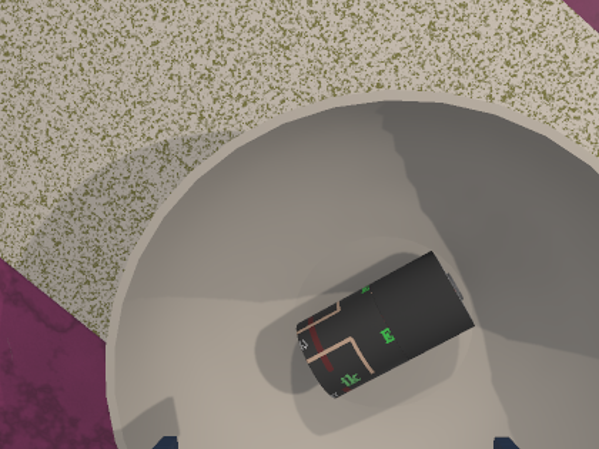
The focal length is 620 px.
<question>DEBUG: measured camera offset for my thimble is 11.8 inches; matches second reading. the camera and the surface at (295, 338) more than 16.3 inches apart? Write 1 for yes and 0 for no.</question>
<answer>0</answer>
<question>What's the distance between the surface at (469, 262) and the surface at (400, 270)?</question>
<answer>1.3 inches</answer>
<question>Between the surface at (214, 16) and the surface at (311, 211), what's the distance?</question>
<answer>3.4 inches</answer>
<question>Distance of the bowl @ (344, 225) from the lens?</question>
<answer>9.8 inches</answer>
